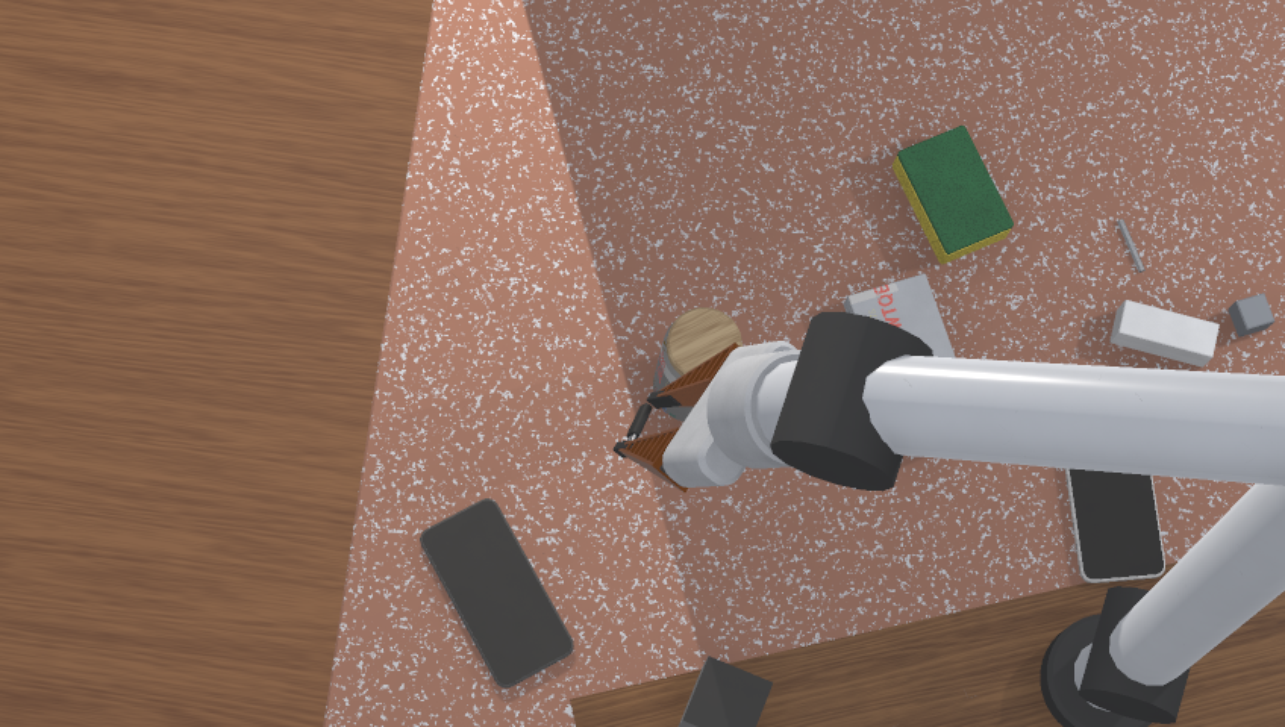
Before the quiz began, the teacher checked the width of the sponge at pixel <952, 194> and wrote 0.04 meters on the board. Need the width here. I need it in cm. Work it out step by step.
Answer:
True span ≈ 4.0 cm (your figure)
Answer: 4.0 cm
